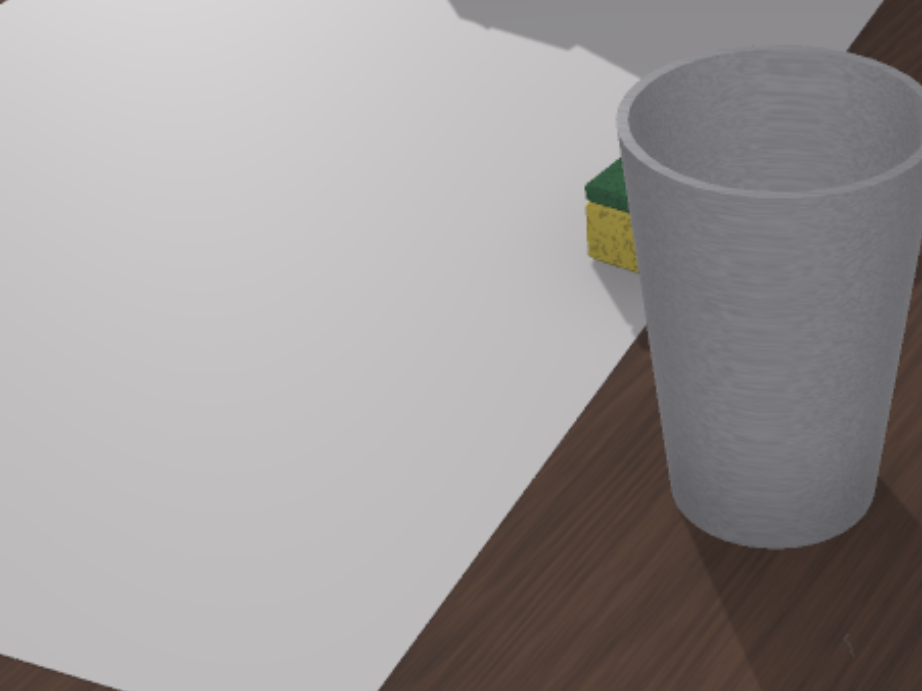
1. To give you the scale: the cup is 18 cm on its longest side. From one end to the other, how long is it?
18 cm.
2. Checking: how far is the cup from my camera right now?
67.8 cm.
